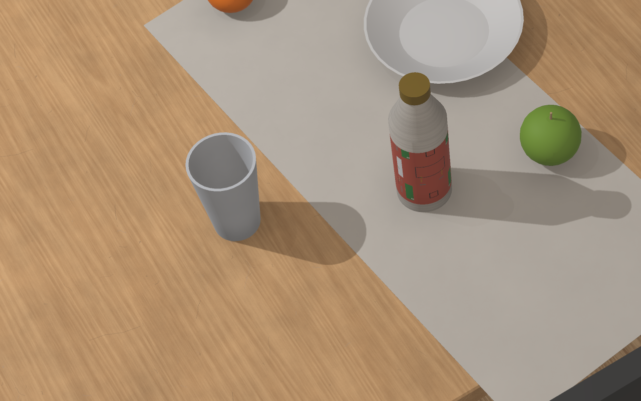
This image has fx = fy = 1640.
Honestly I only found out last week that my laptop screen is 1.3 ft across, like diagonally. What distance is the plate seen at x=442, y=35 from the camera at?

Relative to the camera, the plate seen at x=442, y=35 sits at a depth of 6 ft.

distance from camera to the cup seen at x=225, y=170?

Relative to the camera, the cup seen at x=225, y=170 sits at a depth of 5.6 ft.

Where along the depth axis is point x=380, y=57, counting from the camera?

Along the camera's viewing axis, point x=380, y=57 is 5.9 ft out.

